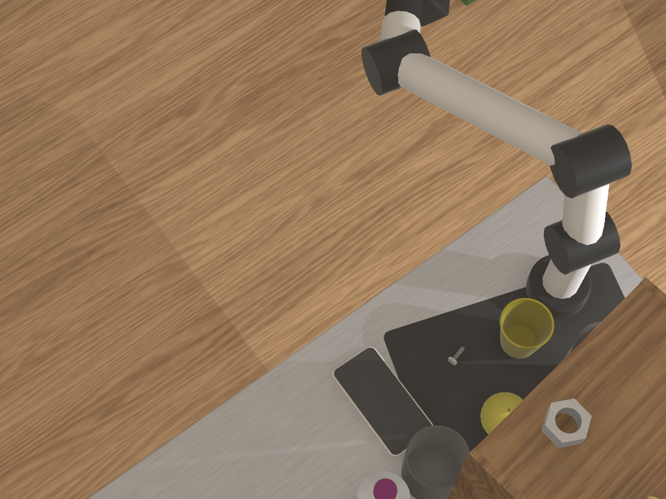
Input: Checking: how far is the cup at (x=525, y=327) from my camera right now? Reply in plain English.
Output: Estimated at 1.698 metres.
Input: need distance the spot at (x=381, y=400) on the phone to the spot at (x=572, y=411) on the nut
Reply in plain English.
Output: I'd say 0.601 metres.
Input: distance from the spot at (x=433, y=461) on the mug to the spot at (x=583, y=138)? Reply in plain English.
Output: Close to 0.507 metres.
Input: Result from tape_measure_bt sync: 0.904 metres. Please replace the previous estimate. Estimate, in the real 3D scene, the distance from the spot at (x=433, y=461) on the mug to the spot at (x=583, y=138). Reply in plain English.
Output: I get 0.904 metres.
